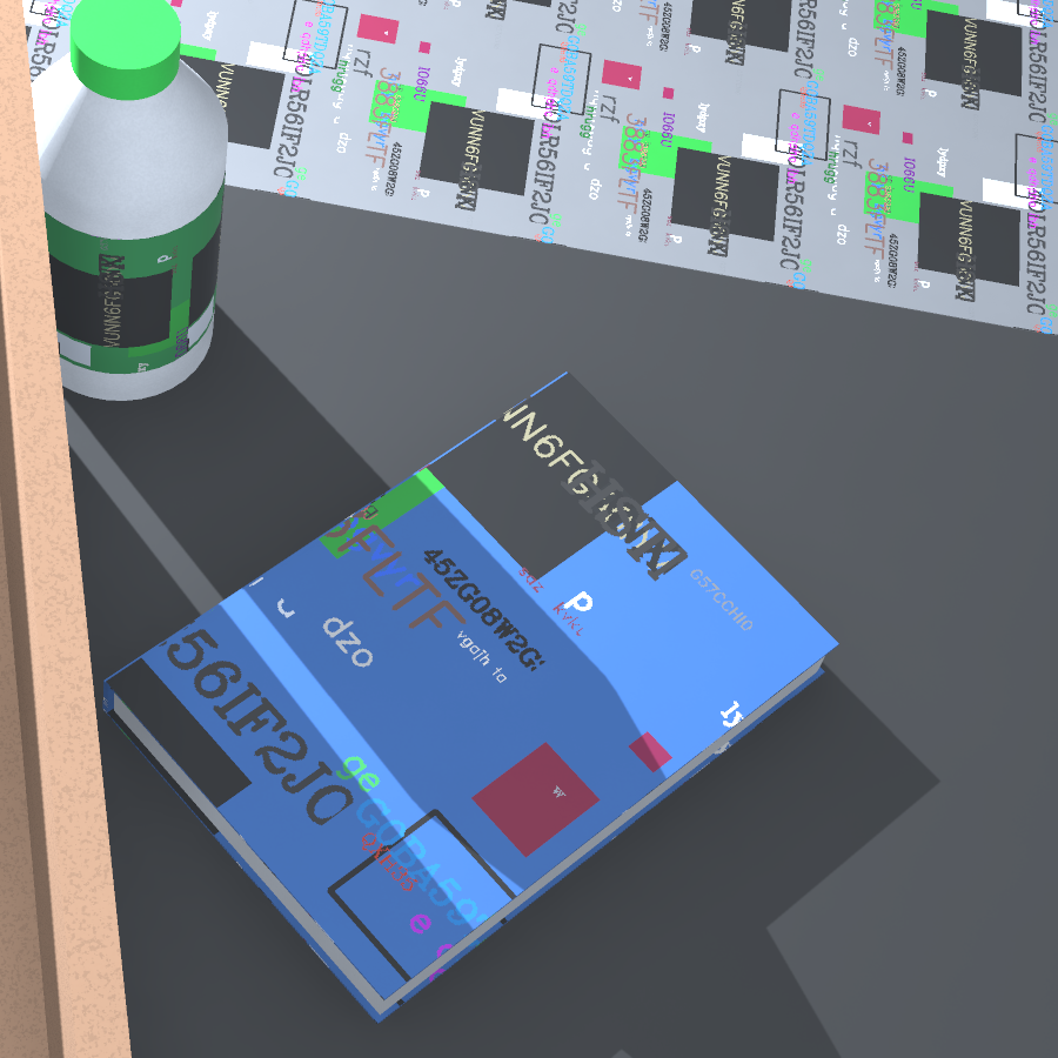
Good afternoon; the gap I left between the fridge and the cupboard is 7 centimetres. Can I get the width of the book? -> 12.5 centimetres
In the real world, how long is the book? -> 18.2 centimetres
